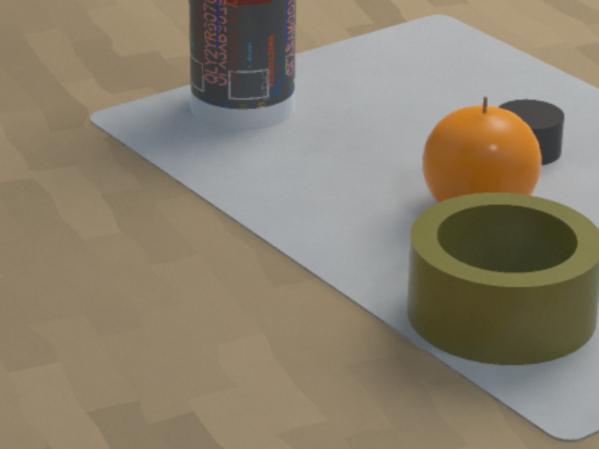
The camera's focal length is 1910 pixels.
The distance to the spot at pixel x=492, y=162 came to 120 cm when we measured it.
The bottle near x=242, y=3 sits 131 cm from the camera.
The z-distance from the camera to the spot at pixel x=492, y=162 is 120 cm.
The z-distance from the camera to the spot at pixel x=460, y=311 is 108.5 cm.
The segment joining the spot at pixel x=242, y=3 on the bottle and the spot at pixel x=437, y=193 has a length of 20.2 cm.
